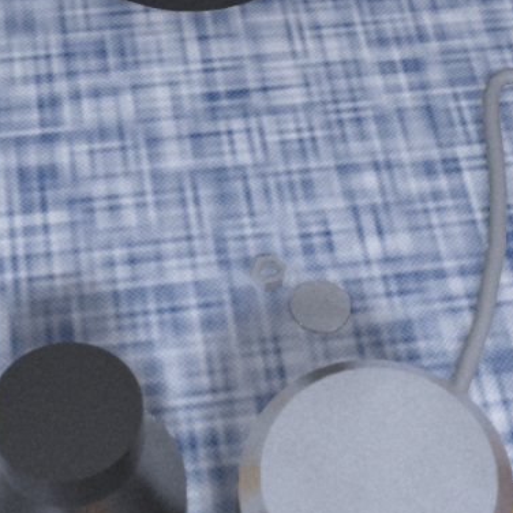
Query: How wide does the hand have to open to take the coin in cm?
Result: 1.8cm
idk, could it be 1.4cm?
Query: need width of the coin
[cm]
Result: 1.8cm
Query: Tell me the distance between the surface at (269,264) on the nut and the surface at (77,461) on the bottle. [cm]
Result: 18cm
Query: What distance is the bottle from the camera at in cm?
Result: 27.1cm
